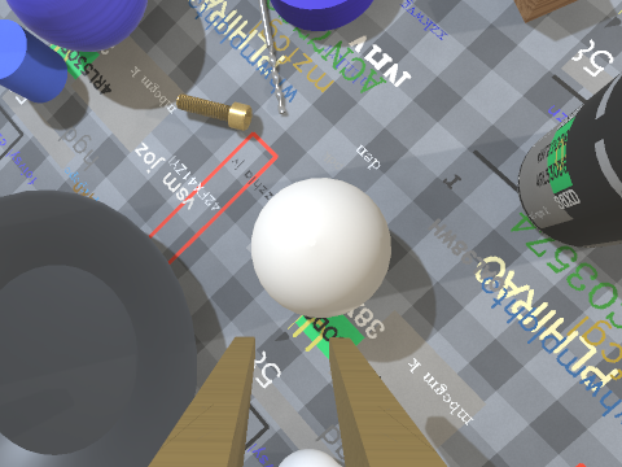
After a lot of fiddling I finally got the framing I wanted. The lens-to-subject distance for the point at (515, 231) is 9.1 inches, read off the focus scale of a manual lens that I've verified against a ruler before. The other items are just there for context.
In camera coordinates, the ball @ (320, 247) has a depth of 7 inches.
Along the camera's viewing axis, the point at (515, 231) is 9.1 inches out.
